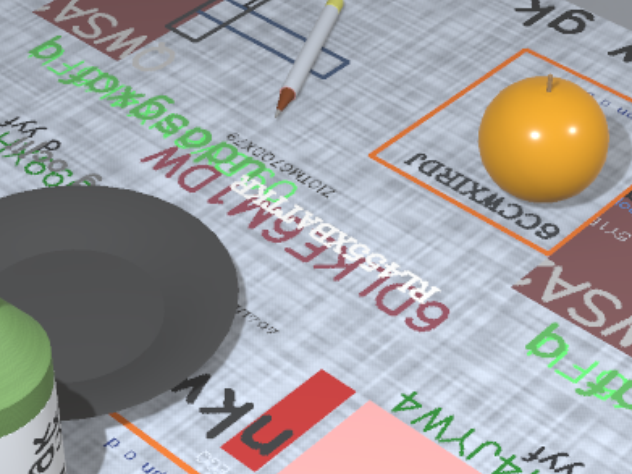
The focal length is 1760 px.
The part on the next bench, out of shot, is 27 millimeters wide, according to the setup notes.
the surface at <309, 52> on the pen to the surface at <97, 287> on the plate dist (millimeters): 230
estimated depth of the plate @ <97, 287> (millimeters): 899
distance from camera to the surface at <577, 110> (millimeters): 922
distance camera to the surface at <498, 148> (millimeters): 927
